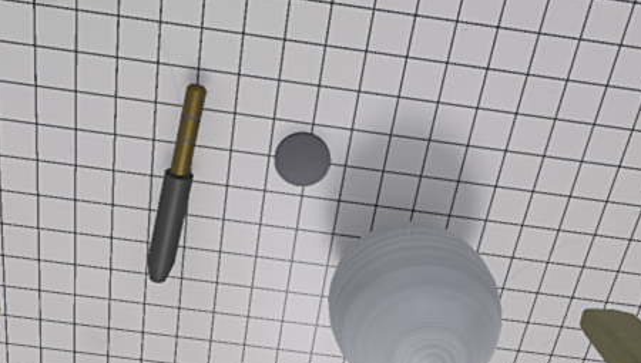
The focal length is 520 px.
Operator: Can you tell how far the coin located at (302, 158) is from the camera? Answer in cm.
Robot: 16.9 cm
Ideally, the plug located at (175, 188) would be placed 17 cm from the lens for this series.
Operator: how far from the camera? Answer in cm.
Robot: 16.4 cm
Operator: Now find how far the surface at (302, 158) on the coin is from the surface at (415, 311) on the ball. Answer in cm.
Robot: 5.9 cm
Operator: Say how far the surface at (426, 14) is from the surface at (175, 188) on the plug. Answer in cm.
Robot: 9.4 cm
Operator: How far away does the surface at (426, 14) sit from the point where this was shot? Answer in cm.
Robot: 15.5 cm
